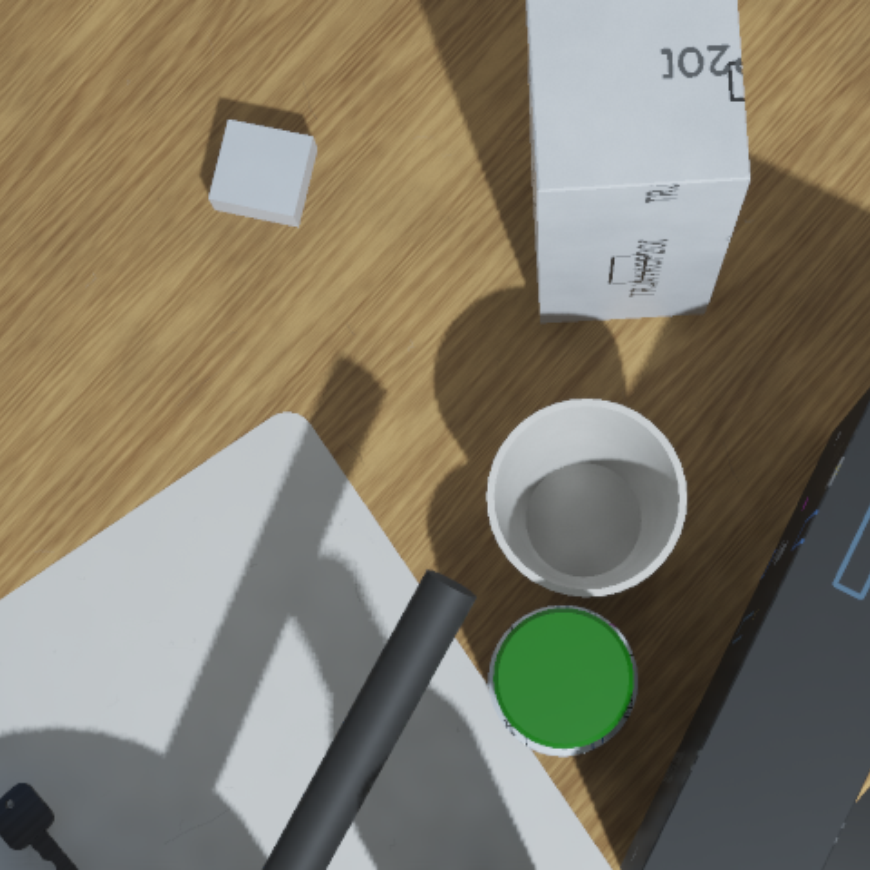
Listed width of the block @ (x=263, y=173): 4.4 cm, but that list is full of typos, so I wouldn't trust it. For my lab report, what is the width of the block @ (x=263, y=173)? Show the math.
Distance from the camera ≈ 95.3 cm
Edges: (218, 163), (308, 183)
Size in pixels = √((308 − 218)² + (183 − 163)²) = 92 px
Focal length ≈ 2100 px
Actual size = distance from the camera × size in pixels / focal length = 95.3 × 92 / 2100 = 4.2 cm
